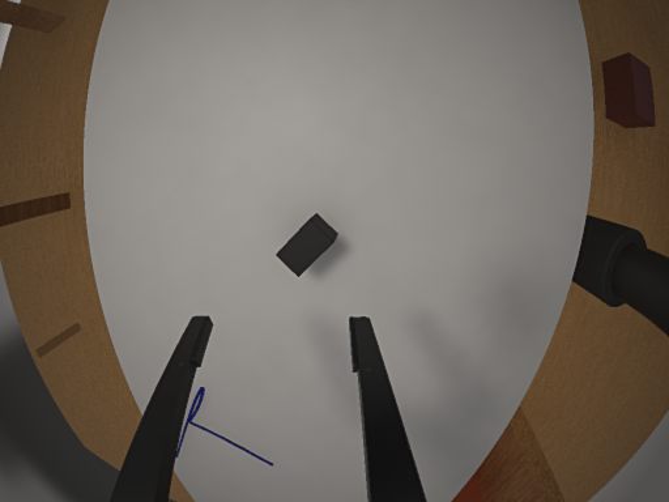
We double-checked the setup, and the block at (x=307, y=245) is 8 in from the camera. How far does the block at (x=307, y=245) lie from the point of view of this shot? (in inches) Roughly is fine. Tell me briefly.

The distance from the camera to the block at (x=307, y=245) is 8 in.

